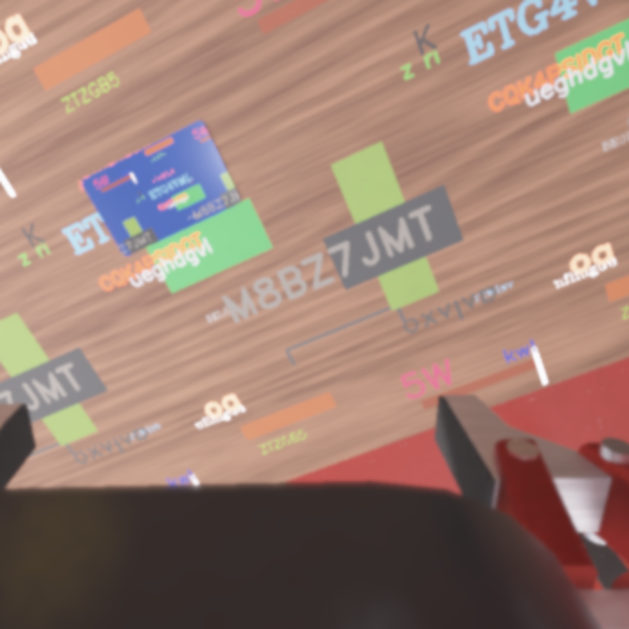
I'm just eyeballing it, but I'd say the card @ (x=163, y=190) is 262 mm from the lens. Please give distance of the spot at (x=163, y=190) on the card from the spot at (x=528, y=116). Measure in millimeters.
222
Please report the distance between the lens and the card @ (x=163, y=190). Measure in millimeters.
292
